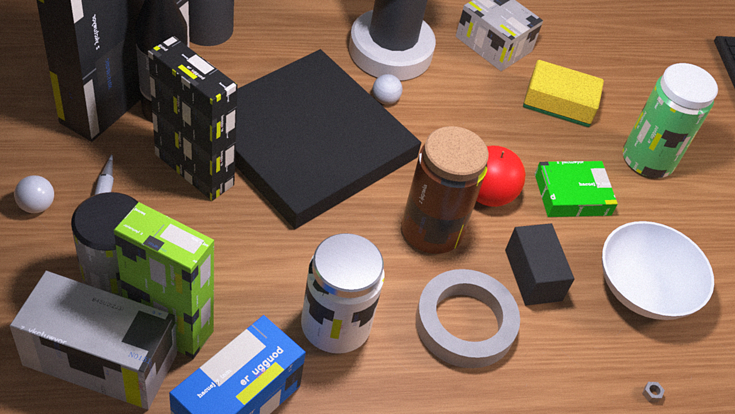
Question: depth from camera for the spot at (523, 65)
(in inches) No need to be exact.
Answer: It's 53 in away.

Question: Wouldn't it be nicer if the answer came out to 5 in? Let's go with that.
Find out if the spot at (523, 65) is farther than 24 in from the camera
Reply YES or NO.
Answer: YES

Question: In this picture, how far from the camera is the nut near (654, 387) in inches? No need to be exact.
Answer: 40 in from the camera.

